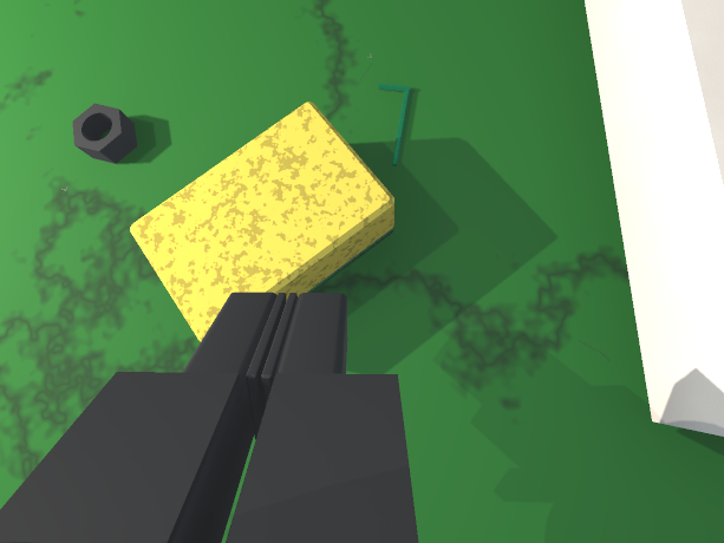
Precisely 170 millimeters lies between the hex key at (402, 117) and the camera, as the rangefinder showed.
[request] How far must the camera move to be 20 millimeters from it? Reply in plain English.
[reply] Going by the figure you gave, it's 150 millimeters.
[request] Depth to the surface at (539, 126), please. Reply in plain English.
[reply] Seen from the camera, the surface at (539, 126) lies at a depth of 167 millimeters.
